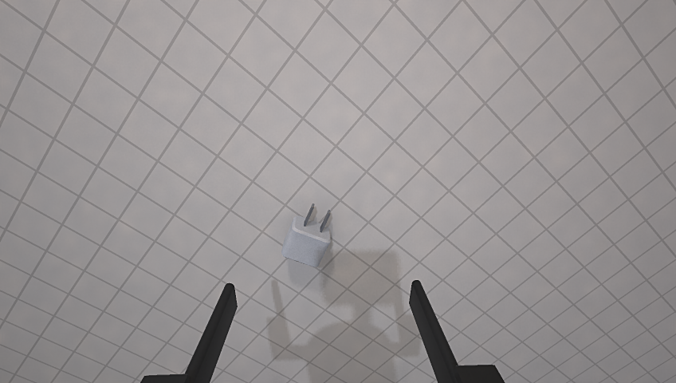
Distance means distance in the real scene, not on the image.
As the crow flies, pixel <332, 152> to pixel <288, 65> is 0.064 m.
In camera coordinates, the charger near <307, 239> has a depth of 0.202 m.
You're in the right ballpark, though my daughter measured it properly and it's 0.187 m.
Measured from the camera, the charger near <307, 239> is 0.187 m away.
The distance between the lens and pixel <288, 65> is 0.169 m.
